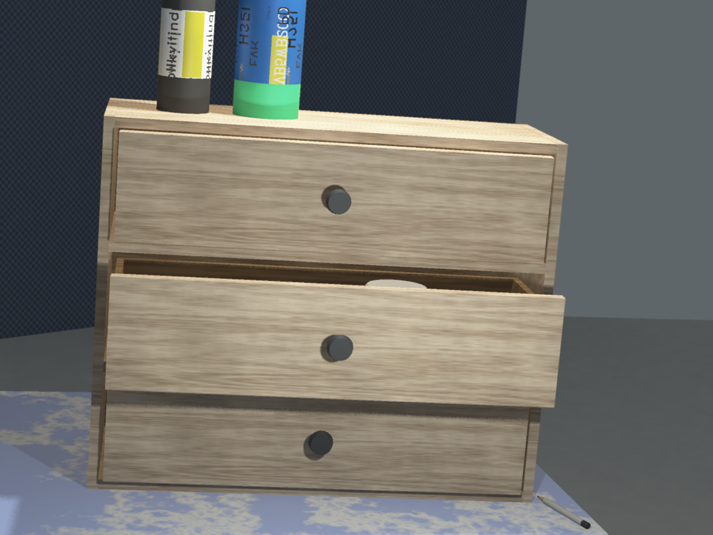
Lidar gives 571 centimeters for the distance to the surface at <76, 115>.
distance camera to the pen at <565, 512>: 180 centimeters.
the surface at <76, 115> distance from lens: 571 centimeters.
